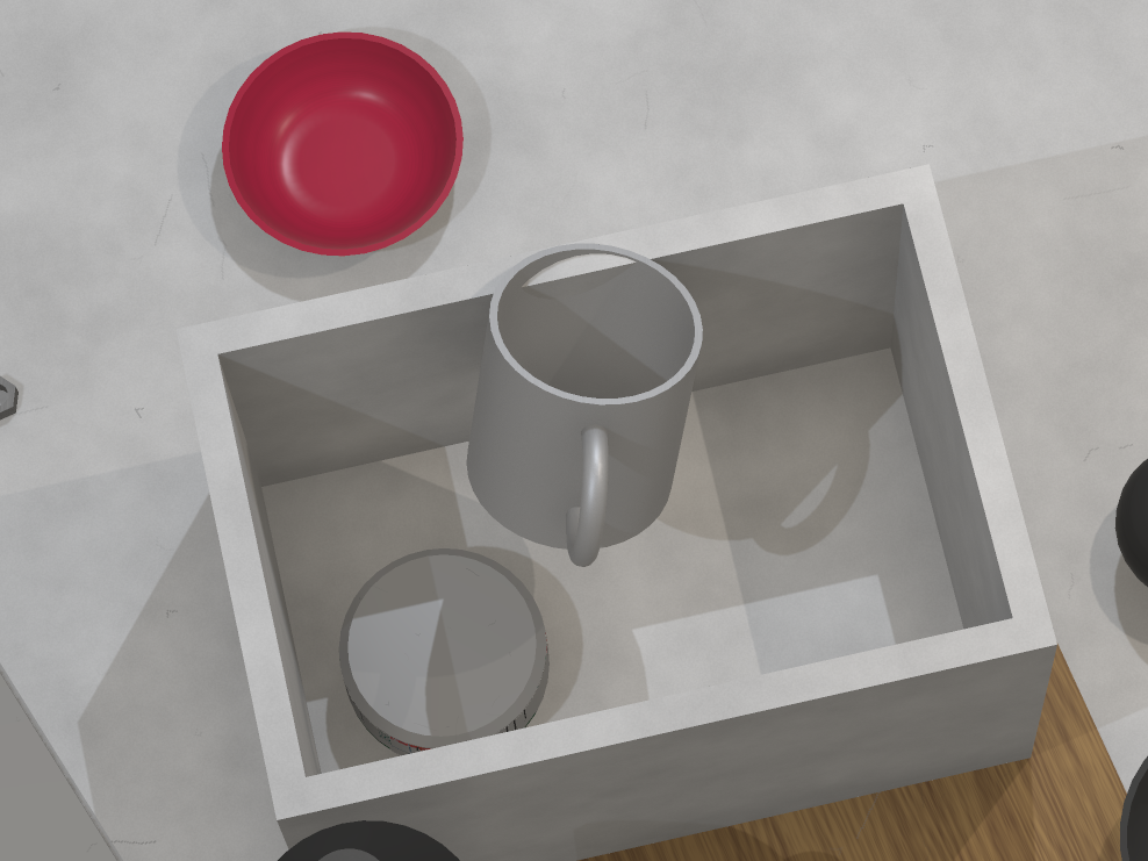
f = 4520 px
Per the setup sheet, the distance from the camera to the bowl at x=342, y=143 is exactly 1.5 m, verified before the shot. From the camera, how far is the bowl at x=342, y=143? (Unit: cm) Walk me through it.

Depth ≈ 150.0 cm (as stated)
Answer: 150.0 cm
